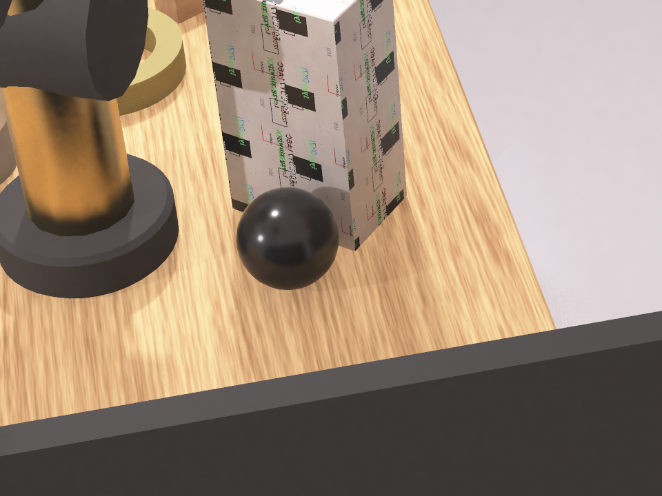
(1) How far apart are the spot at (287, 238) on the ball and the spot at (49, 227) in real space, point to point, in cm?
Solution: 17
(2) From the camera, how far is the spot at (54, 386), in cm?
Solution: 124
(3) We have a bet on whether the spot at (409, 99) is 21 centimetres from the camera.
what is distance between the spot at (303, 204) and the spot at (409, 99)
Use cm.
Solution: 22
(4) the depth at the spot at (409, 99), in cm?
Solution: 145
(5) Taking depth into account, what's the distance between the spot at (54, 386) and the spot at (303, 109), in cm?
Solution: 24
